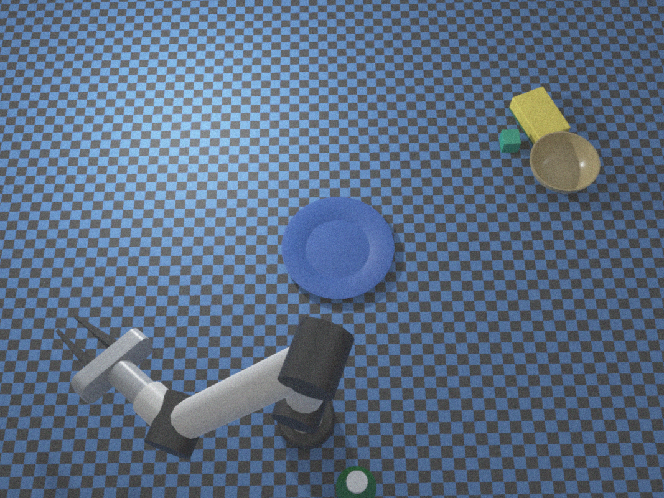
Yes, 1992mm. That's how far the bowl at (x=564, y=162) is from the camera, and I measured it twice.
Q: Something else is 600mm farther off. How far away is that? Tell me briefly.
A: That comes to 2592mm.
